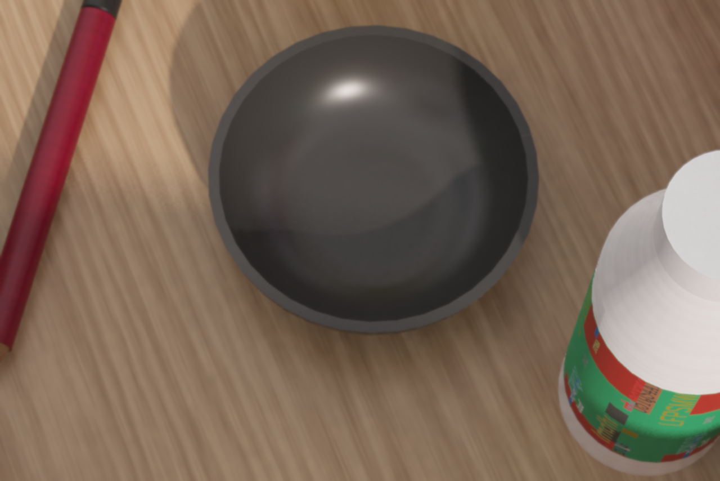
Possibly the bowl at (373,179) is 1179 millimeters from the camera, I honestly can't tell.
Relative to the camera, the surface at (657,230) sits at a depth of 422 millimeters.
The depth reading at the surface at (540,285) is 553 millimeters.
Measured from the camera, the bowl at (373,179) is 559 millimeters away.
